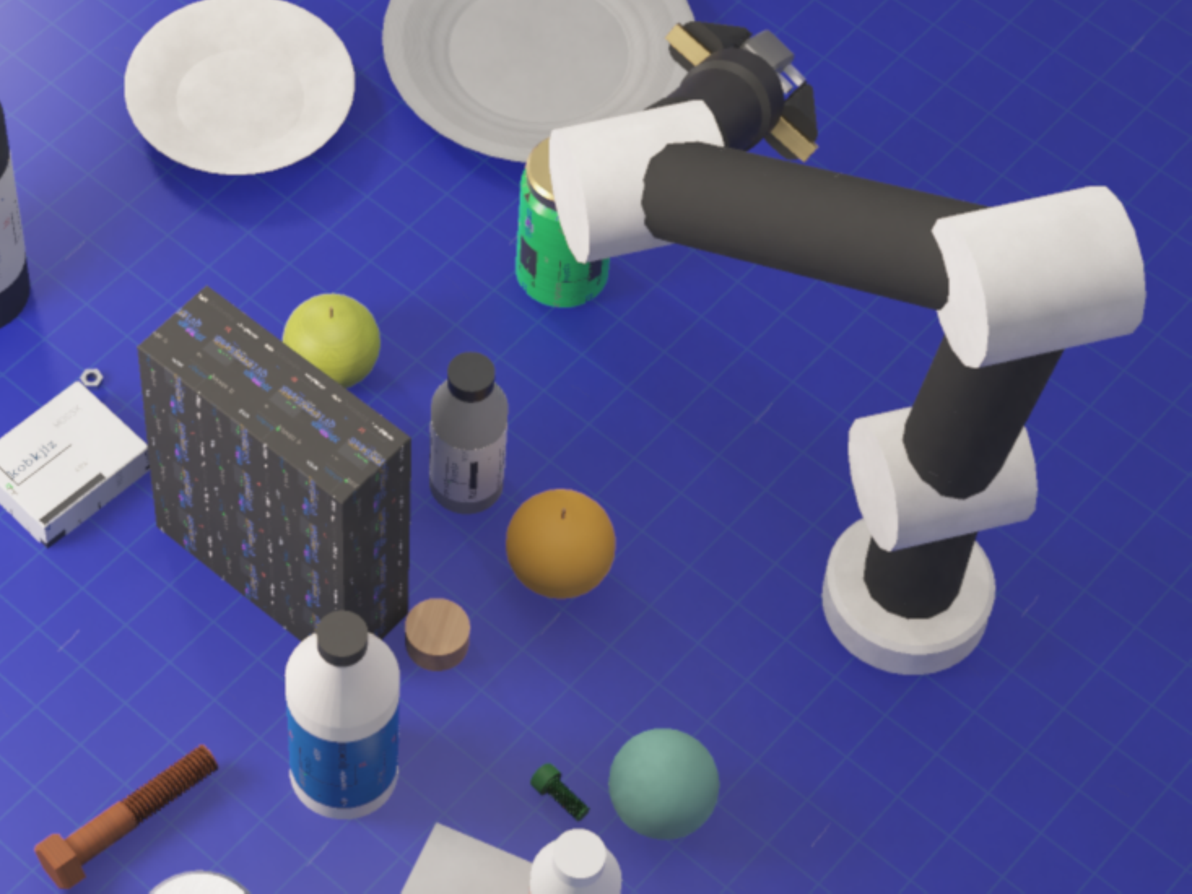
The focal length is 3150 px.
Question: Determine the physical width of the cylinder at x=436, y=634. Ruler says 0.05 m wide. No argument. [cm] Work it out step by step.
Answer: Physical span = 5.0 cm (your figure)
There's nothing to calculate: the width is 5.0 cm.
